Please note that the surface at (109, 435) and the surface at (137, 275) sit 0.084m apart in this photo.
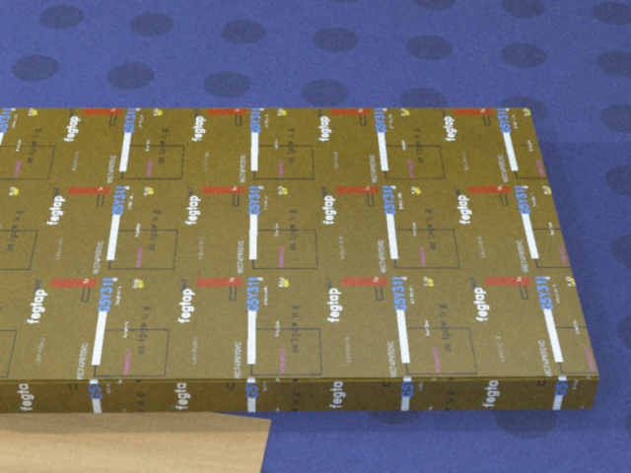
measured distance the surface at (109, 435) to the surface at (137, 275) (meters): 0.084
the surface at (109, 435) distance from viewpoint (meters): 0.563
